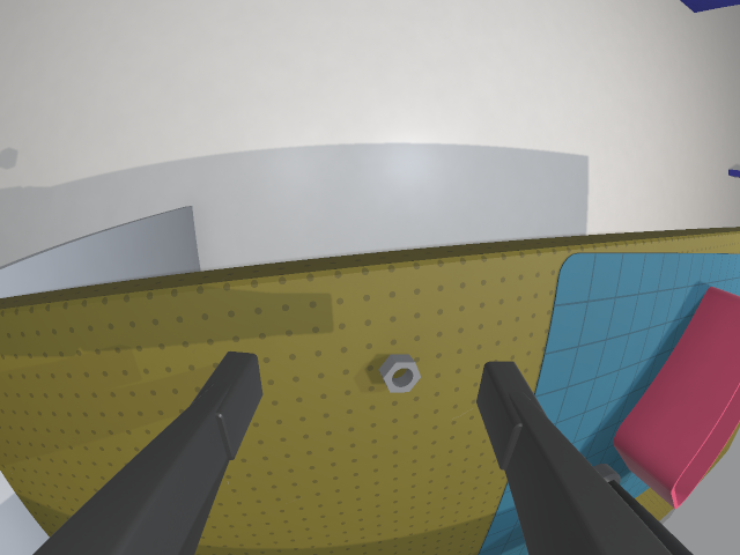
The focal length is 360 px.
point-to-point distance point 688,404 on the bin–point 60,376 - 430 millimeters.
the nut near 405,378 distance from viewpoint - 164 millimeters.
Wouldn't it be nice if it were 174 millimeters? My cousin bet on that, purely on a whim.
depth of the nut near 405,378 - 164 millimeters.
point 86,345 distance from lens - 124 millimeters.
